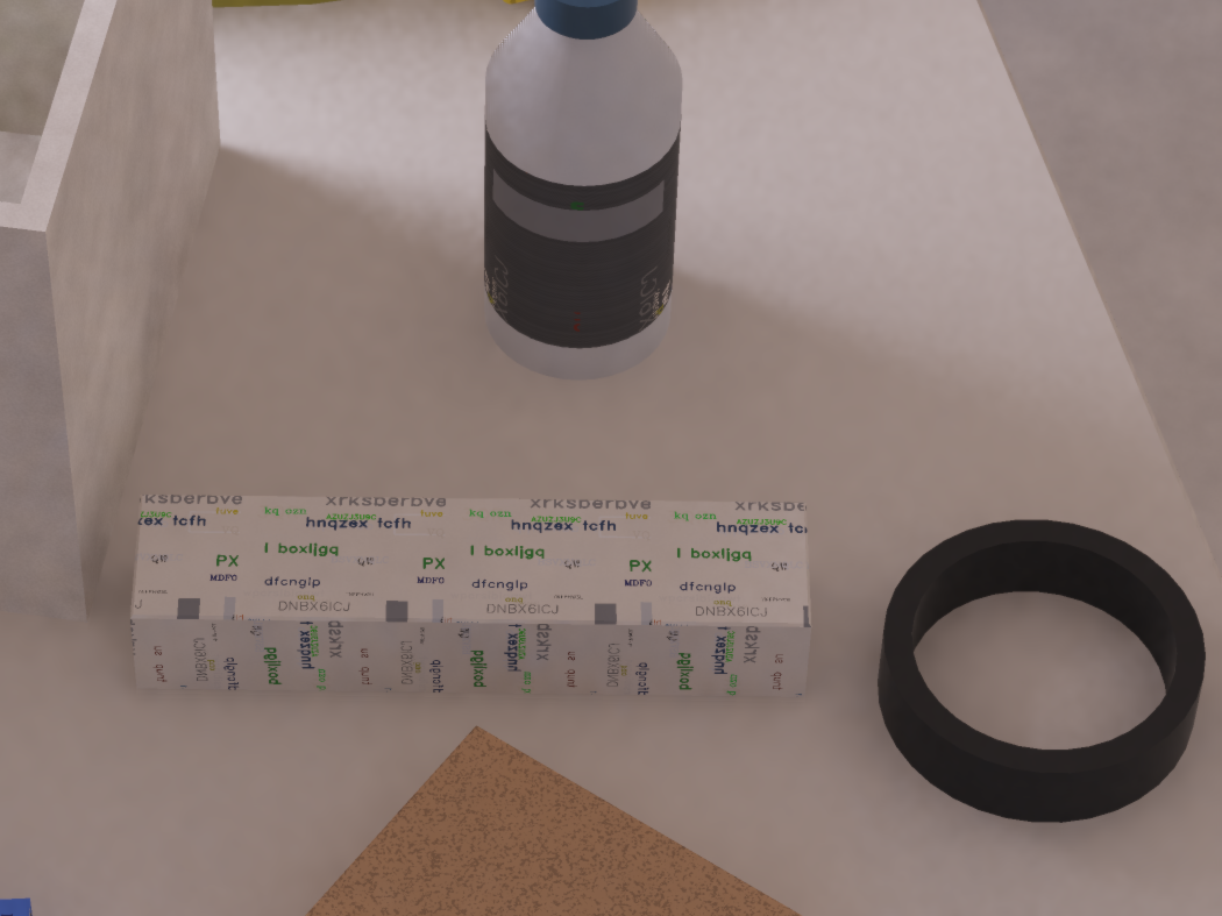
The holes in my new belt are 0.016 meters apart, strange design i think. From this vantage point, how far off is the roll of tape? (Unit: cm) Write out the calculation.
Actual size ≈ 9.1 cm
Endpoints: (881, 648), (1198, 693)
Size in pixels = √((1198 - 881)² + (693 - 648)²) = 320 px
Focal length ≈ 4430 px
Depth = focal length × actual size / size in pixels = 4430 × 9.1 / 320 = 126.0 cm
